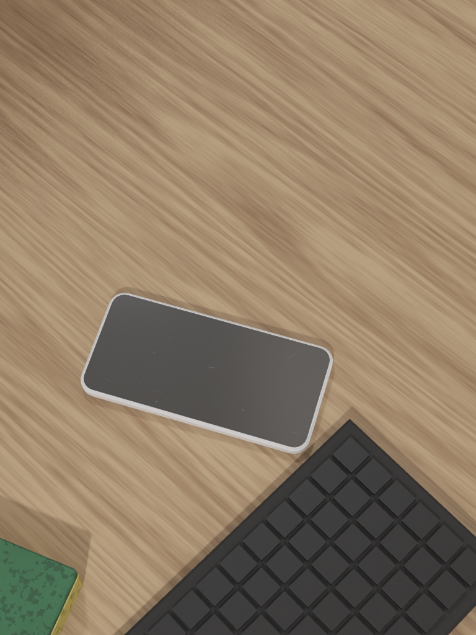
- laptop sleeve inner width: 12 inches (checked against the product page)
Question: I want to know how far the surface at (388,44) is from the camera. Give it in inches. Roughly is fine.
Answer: 34

